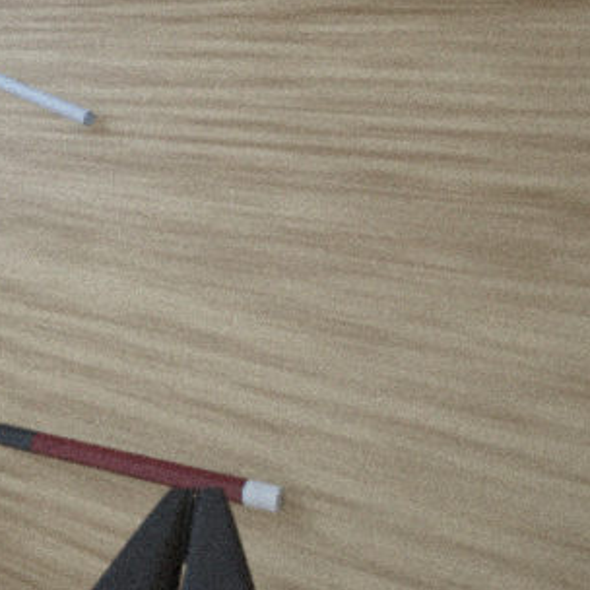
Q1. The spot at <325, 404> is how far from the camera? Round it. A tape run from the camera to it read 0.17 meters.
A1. 0.17 meters.

